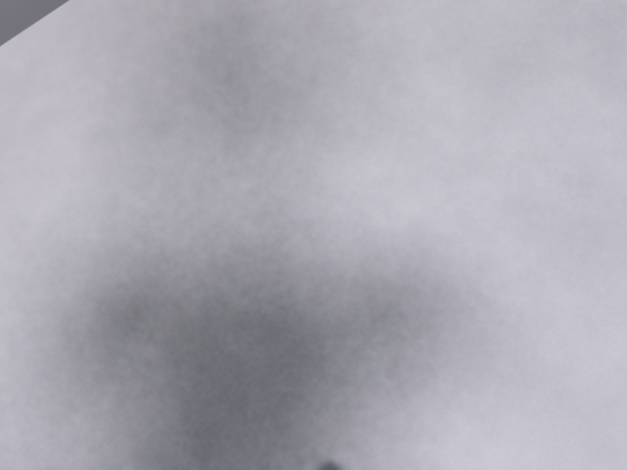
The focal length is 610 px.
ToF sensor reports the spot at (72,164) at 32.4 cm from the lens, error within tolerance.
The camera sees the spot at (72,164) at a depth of 32.4 cm.
